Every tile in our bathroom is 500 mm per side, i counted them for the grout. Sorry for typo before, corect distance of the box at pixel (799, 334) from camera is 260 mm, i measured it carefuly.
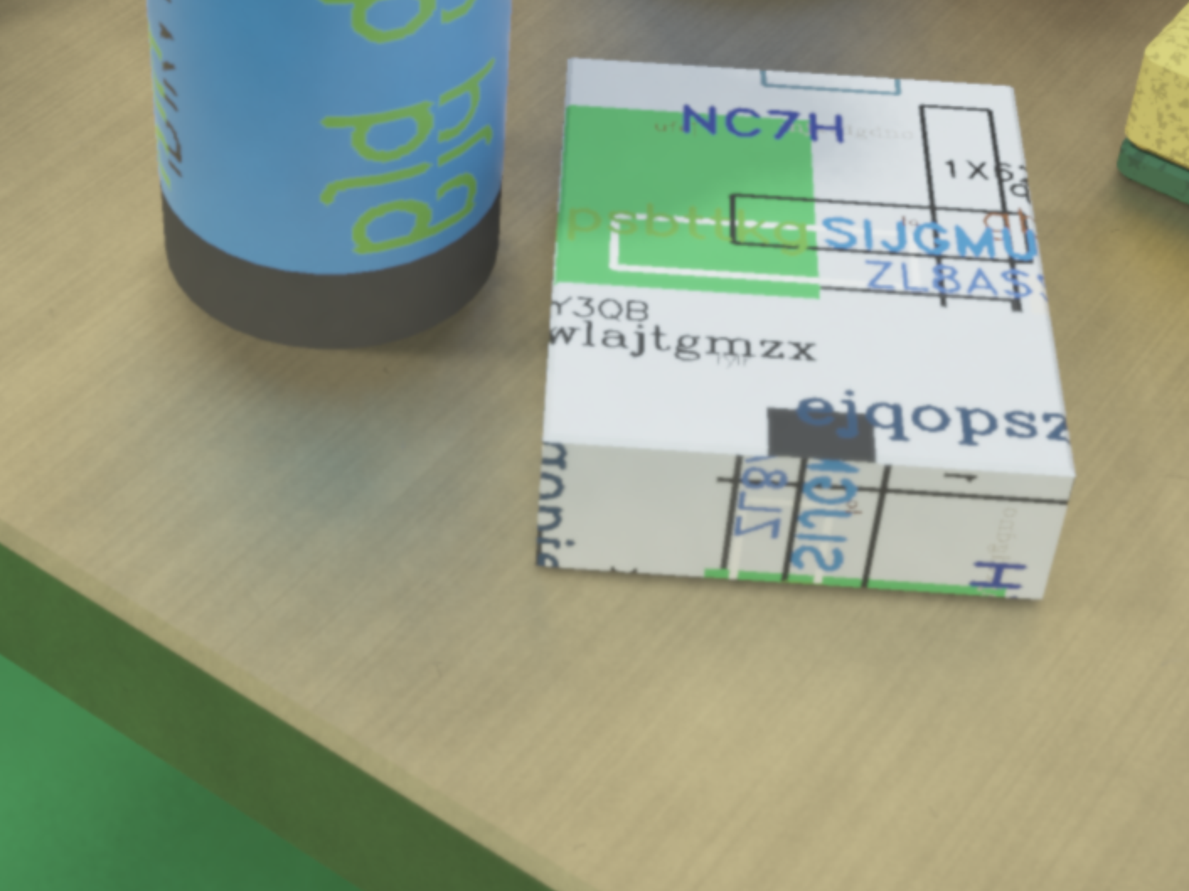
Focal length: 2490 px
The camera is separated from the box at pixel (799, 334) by 260 mm.
